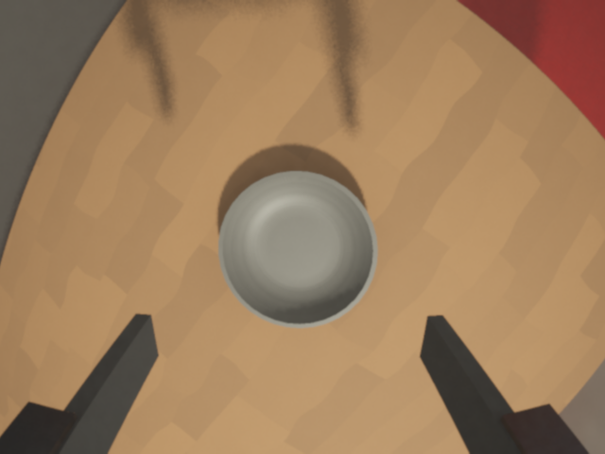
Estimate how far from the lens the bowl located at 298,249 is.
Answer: 0.247 m
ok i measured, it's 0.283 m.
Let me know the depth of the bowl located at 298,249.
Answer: 0.283 m
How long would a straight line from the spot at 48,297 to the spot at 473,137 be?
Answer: 0.442 m
